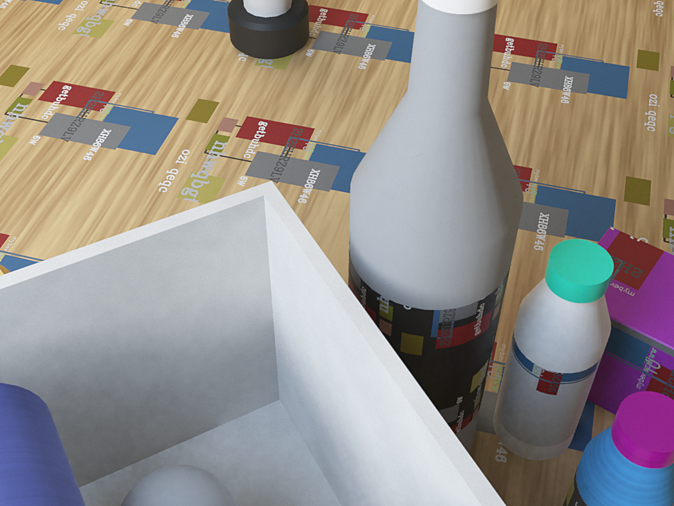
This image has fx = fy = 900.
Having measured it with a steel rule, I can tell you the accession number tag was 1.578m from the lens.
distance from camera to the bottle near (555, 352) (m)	0.445
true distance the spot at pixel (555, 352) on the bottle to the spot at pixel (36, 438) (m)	0.244
